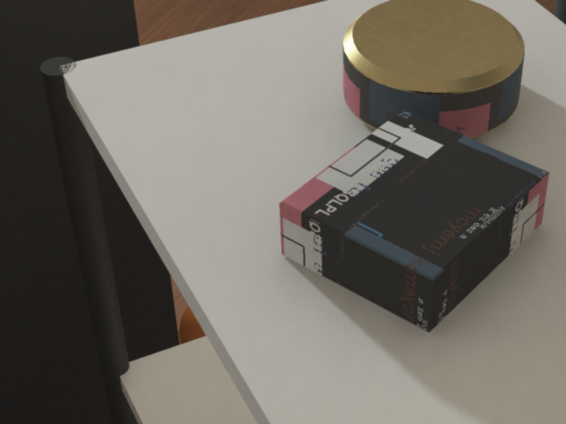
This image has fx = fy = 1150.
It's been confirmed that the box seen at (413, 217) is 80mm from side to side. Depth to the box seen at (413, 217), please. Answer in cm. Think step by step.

Real size = 8.0 cm, as given
Edges: (328, 167), (502, 260)
Size in the image = sqrt((502 - 328)^2 + (260 - 167)^2) = 197 px
Depth = focal length * real size / size in the image = 1150 * 8.0 / 197 = 46.7 cm
